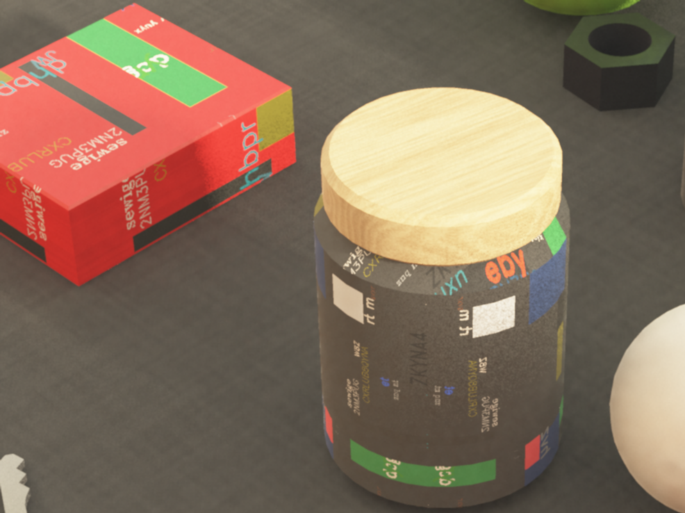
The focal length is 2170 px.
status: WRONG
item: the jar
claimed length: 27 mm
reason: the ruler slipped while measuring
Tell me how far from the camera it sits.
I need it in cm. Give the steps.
Physical span ≈ 10.7 cm
Edge pixels: (441, 88), (441, 508)
Span in pixels = 508 - 88 = 420 px
Distance from the camera = focal length * physical span / span in pixels = 2170 * 10.7 / 420 = 55.3 cm
